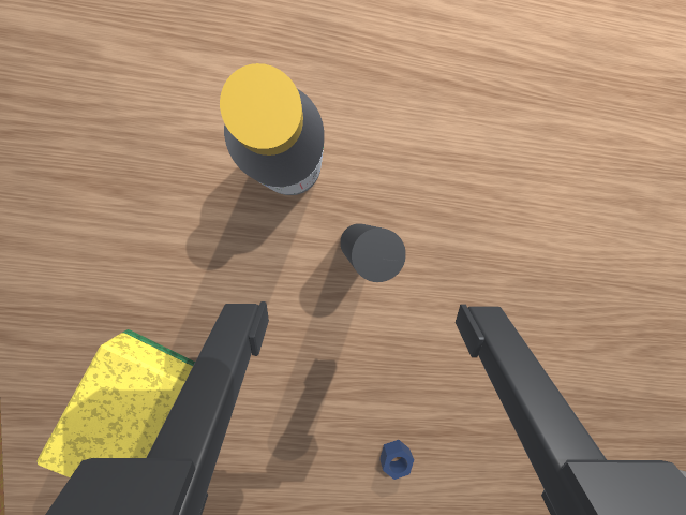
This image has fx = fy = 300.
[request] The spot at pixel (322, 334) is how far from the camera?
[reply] around 10.2 inches
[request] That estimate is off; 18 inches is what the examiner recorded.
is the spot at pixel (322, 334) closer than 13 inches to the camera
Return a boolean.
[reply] false
